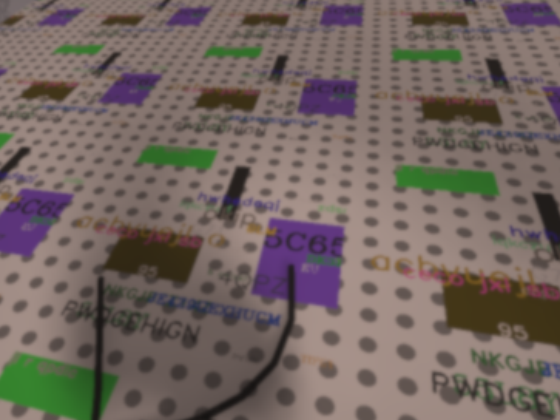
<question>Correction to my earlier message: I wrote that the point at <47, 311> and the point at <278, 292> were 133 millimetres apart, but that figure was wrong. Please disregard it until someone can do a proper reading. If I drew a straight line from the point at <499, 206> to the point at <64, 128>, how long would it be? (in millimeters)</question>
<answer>about 304 millimetres</answer>
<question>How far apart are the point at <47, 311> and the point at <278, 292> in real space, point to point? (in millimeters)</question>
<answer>about 117 millimetres</answer>
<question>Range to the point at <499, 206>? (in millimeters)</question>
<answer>about 249 millimetres</answer>
